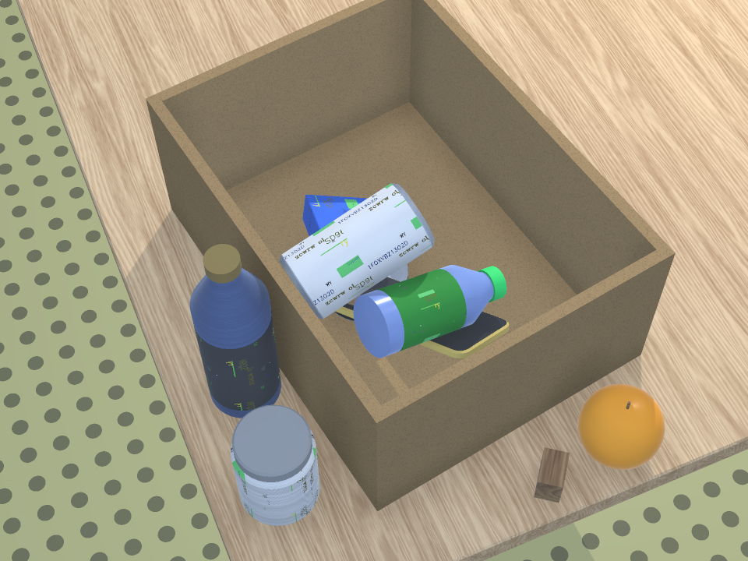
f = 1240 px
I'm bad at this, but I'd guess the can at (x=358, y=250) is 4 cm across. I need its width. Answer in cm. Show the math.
Depth ≈ 105.8 cm
Endpoints: (337, 218), (379, 281)
Apparent span = √((379 − 337)² + (281 − 218)²) = 76 px
Actual span = depth × apparent span / focal length = 105.8 × 76 / 1240 = 6.5 cm
